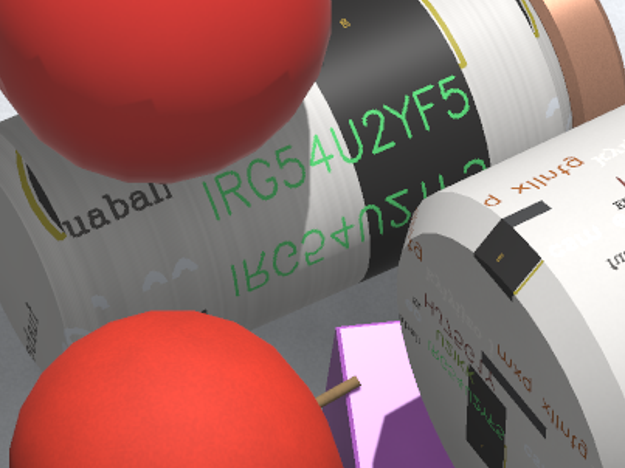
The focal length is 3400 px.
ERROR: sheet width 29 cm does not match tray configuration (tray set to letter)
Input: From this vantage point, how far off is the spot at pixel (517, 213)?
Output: Approx. 63.8 cm
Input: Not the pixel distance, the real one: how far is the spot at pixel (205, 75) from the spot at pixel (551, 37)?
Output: Approx. 11.8 cm
